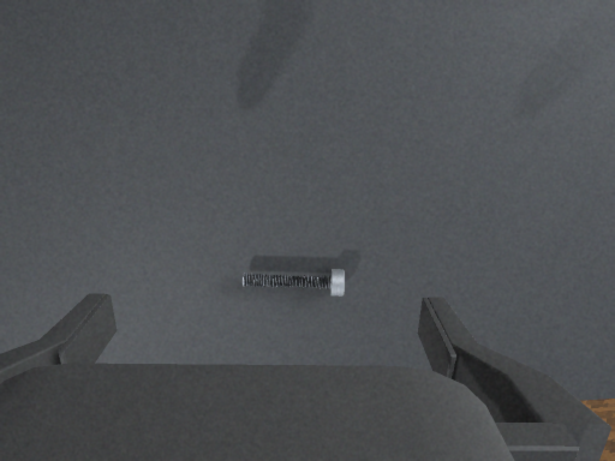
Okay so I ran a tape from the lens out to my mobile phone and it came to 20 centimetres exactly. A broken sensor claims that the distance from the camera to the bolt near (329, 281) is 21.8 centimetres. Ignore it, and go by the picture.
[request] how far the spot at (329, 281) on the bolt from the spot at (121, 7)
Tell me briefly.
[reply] approx 12.7 centimetres
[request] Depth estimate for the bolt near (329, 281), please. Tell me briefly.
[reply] About 18 centimetres.
